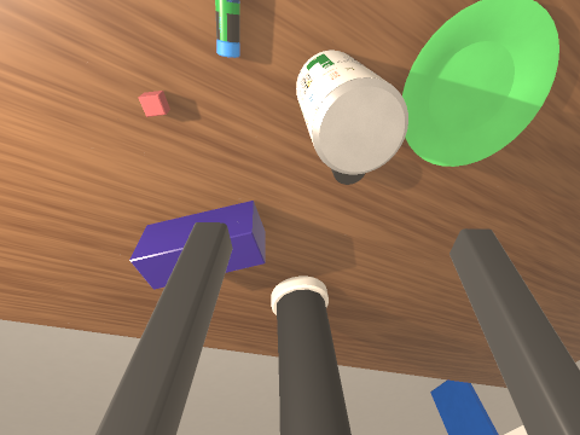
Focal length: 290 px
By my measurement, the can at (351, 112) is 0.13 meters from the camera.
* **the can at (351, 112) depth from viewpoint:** 0.13 meters
